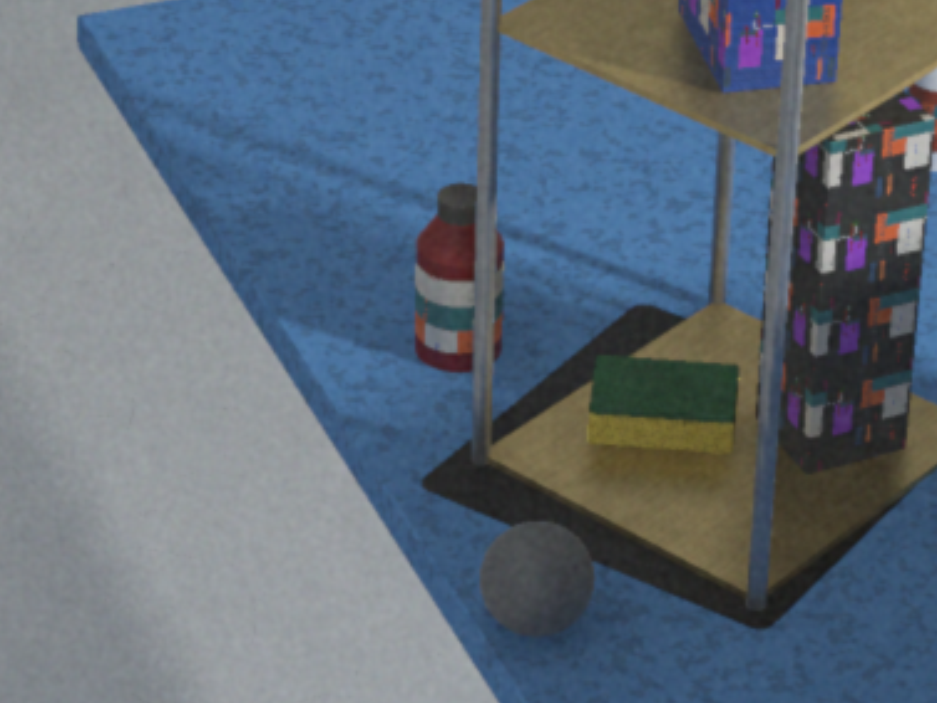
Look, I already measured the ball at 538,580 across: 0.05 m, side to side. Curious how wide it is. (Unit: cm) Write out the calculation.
Actual size = 5.0 cm (from the question)
Answer: 5.0 cm
